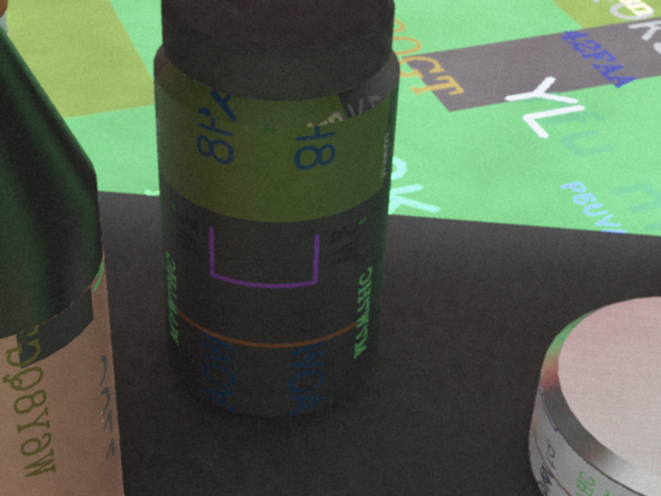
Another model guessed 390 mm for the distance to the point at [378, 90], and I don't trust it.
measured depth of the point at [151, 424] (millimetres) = 380
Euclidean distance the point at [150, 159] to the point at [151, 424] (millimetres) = 170
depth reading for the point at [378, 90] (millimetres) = 329
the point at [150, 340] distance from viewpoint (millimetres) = 410
